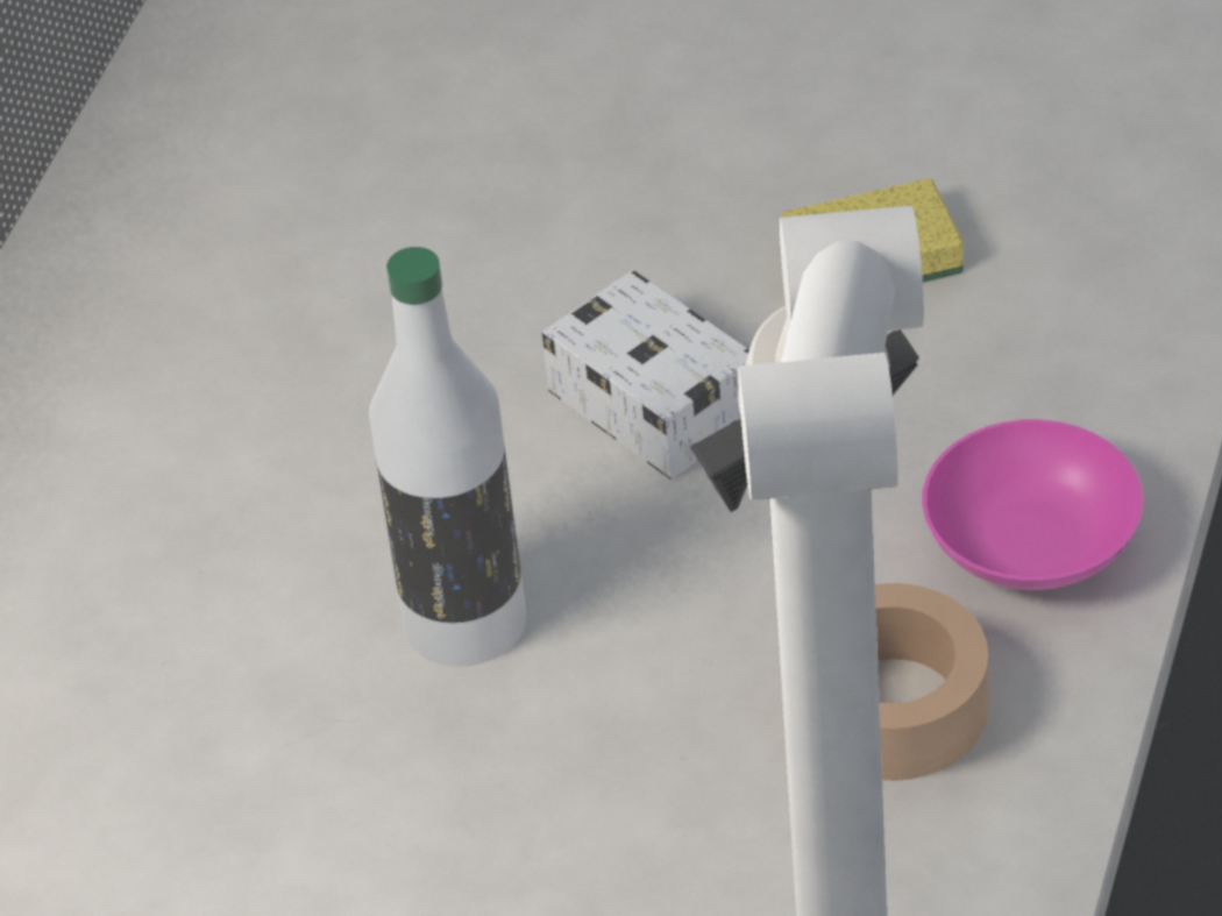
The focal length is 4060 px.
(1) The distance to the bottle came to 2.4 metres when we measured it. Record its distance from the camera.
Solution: 2.4 metres
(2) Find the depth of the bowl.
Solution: about 2.59 metres
